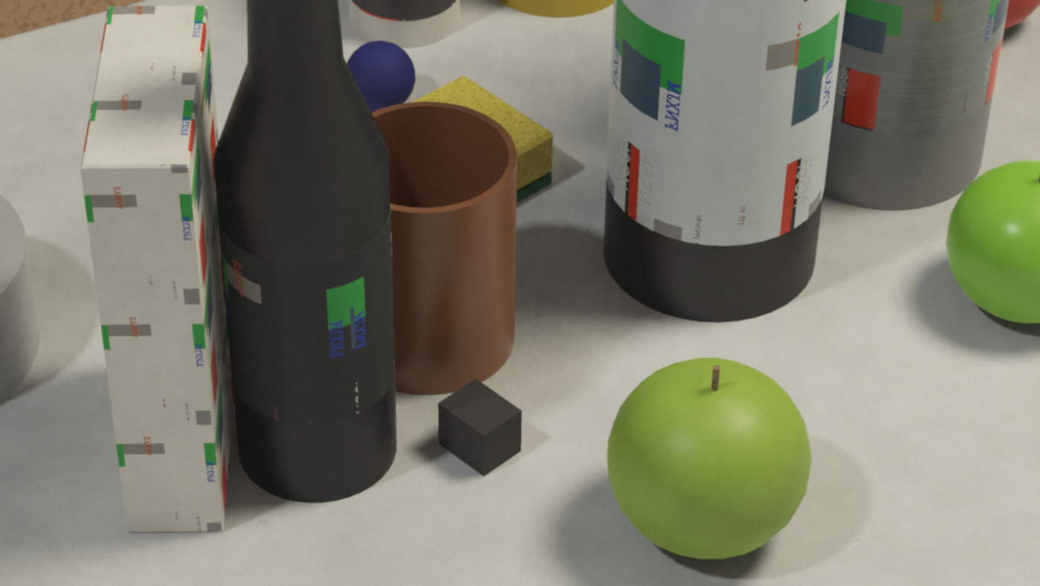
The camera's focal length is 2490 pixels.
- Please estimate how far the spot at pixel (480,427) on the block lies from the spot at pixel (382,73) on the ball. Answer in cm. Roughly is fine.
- ~22 cm
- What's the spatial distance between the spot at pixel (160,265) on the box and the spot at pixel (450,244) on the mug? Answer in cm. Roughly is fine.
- 13 cm
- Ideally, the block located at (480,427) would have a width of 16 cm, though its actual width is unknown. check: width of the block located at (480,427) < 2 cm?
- no
